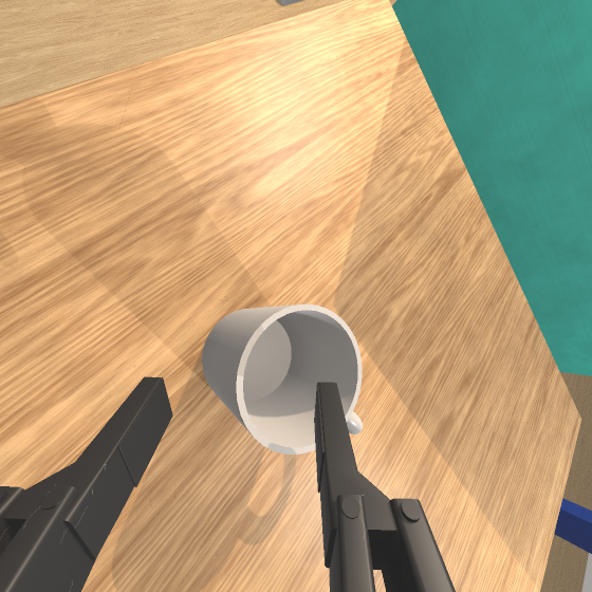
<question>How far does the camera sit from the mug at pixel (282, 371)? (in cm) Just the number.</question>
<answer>20.9</answer>
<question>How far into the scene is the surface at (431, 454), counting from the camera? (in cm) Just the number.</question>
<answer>29.5</answer>
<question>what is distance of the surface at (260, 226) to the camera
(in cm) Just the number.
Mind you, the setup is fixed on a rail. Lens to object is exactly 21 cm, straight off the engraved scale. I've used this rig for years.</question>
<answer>21</answer>
